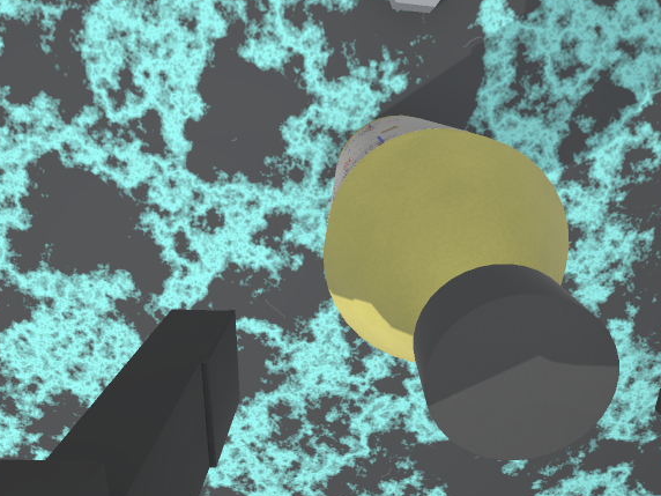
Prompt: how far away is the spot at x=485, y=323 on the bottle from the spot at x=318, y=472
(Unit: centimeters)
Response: Around 29.4 cm.

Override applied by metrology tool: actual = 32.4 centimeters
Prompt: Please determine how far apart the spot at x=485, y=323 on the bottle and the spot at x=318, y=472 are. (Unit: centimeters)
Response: The stated value is 32.4 cm.

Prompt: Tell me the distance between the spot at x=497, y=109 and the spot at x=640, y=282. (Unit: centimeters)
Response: I get 15.1 cm.

